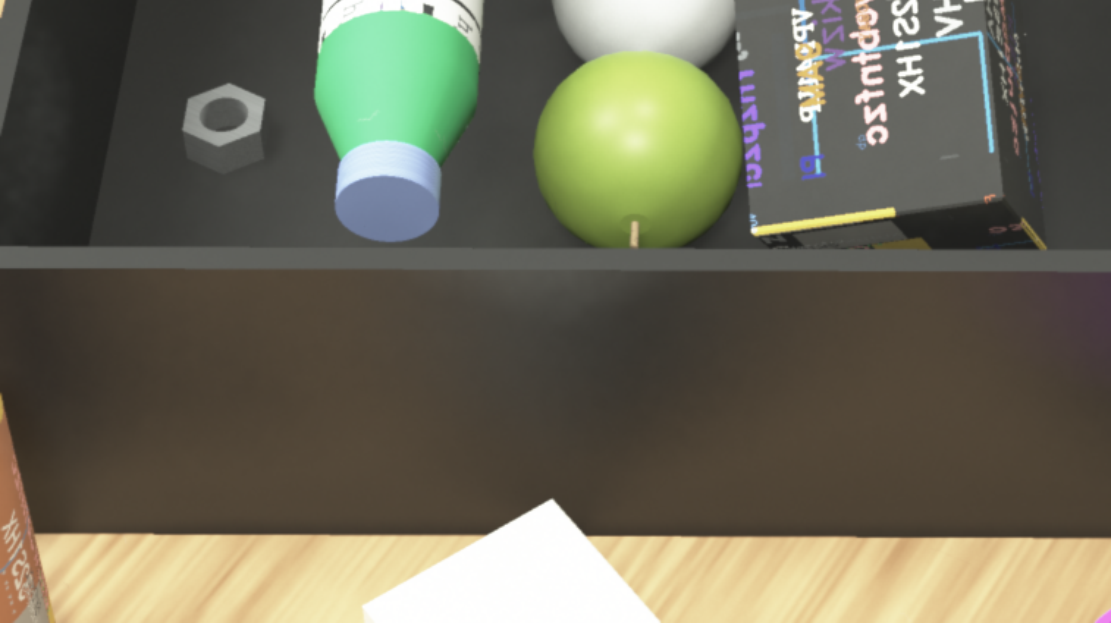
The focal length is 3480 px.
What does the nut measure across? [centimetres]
It's about 2.8 centimeters across.
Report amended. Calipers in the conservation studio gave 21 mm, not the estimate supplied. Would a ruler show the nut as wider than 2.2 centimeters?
No.
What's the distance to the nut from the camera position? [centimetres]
88.4 centimeters.
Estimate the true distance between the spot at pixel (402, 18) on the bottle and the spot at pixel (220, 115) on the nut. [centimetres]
Straight line: 12.5 centimeters.
